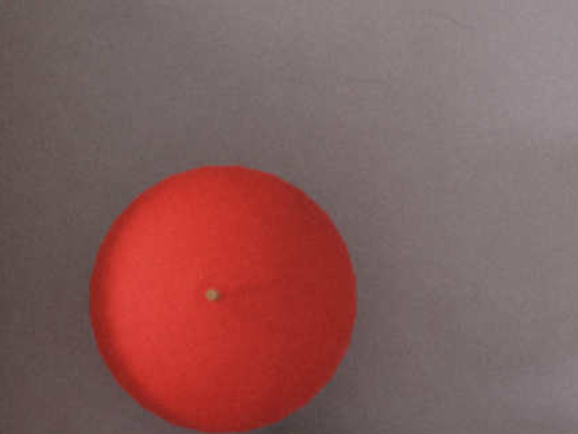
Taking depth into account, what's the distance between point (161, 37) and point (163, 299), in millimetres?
98
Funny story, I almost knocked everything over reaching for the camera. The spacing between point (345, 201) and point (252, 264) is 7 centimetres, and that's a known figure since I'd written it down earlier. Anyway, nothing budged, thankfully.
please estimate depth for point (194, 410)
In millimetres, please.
324
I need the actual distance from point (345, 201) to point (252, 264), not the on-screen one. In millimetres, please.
70
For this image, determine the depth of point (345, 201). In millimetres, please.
380
